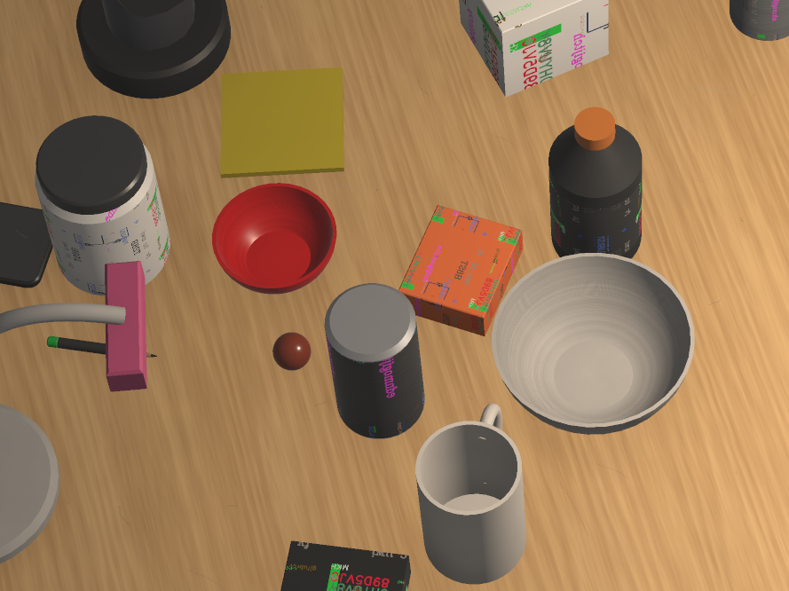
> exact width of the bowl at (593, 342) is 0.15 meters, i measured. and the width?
0.15 meters.
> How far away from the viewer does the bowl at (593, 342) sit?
2.38 meters.
